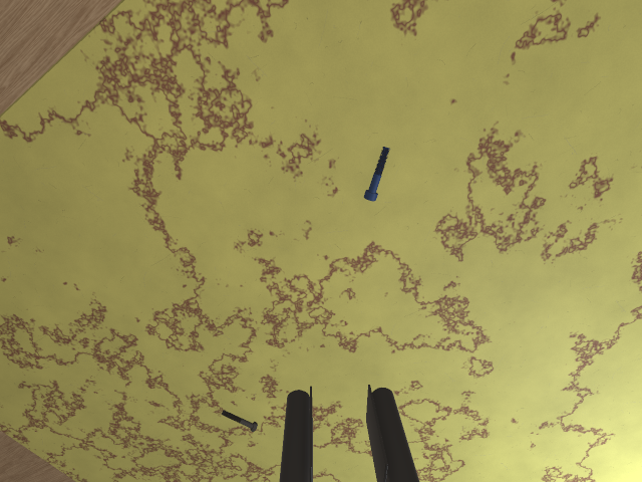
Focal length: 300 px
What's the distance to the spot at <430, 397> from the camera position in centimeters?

About 30 cm from the camera.

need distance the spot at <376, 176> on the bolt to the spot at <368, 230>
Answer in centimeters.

approx 4.4 cm

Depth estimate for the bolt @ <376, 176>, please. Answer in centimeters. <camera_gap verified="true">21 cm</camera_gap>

21 cm.

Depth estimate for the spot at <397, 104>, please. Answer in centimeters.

19.9 cm.

